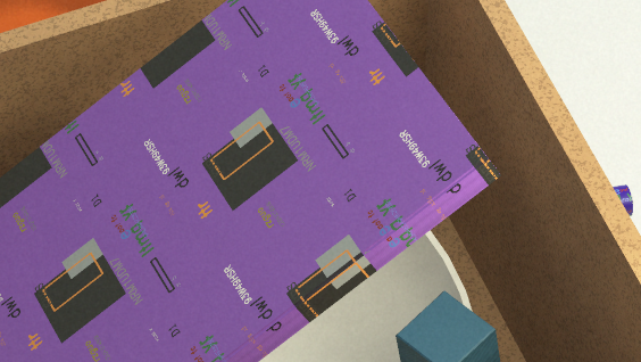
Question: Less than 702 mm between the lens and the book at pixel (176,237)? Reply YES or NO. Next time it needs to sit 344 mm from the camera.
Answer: NO.

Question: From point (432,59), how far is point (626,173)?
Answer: 126 mm.

